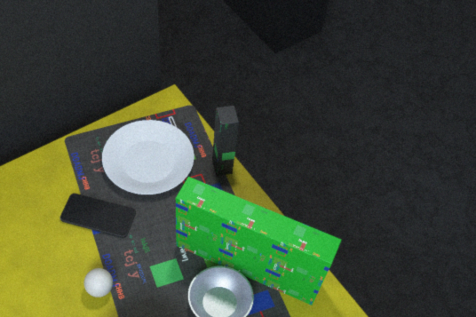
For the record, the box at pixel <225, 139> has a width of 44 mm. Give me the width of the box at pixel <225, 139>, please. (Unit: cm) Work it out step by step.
Real size = 4.4 cm (given)
So the width is 4.4 cm.
